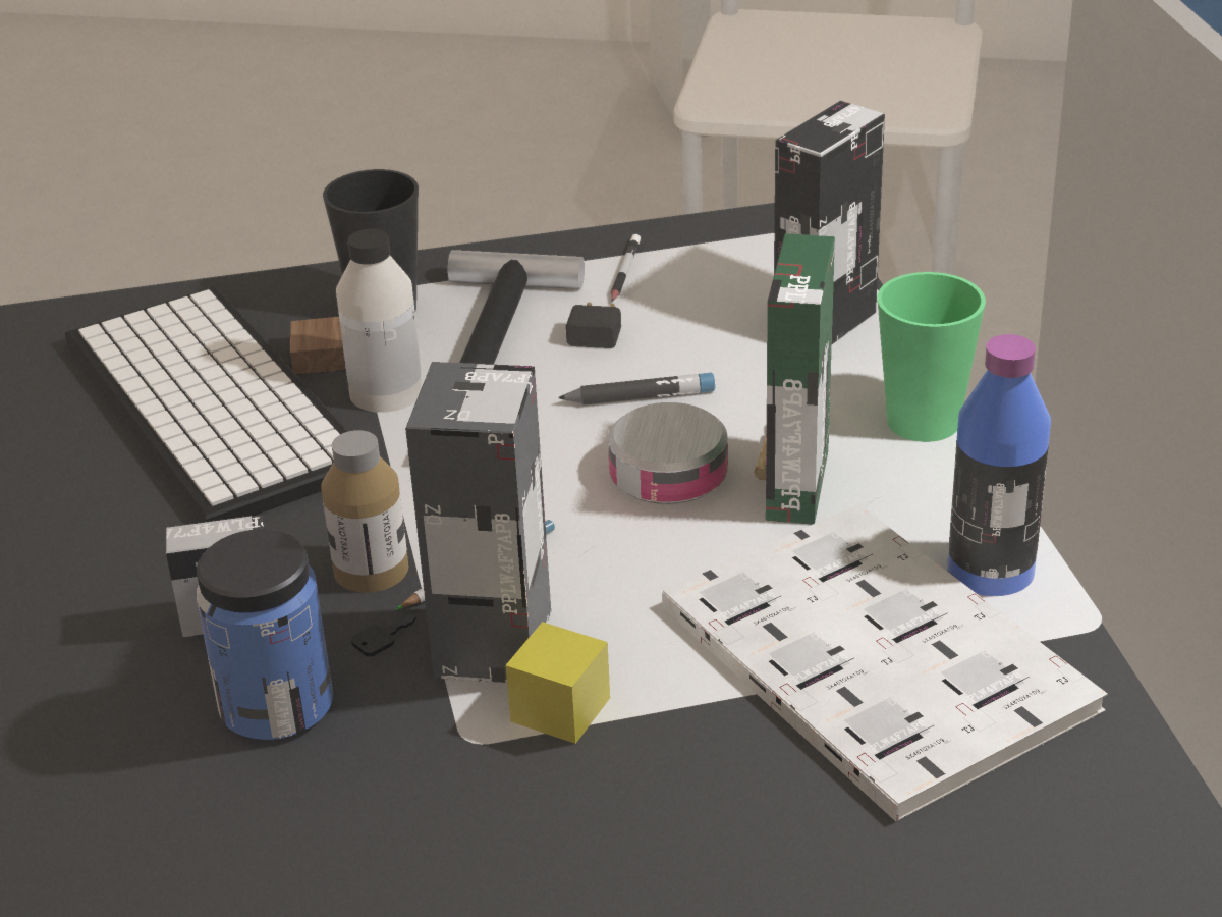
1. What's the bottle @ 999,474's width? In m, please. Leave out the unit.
0.06
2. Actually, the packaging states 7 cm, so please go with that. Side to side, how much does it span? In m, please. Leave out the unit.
0.07
